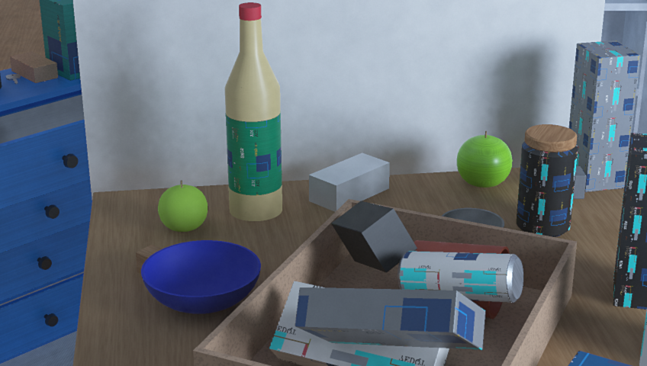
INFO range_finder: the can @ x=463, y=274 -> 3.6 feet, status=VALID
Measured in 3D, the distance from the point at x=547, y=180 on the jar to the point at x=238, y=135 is 1.2 feet.
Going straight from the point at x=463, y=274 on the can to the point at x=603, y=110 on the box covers 1.4 feet.
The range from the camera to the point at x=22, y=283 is 6.6 feet.
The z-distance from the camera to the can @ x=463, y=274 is 3.6 feet.
